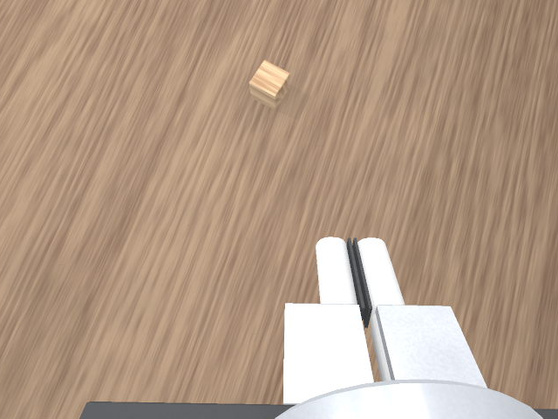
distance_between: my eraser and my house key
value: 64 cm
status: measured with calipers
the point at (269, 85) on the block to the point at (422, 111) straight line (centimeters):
16.6
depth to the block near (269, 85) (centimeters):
35.2
